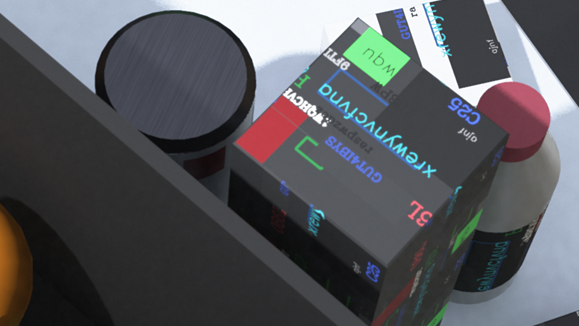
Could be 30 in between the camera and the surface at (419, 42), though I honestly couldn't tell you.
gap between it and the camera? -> Around 36.2 in
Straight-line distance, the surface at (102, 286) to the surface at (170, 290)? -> Around 2.9 in
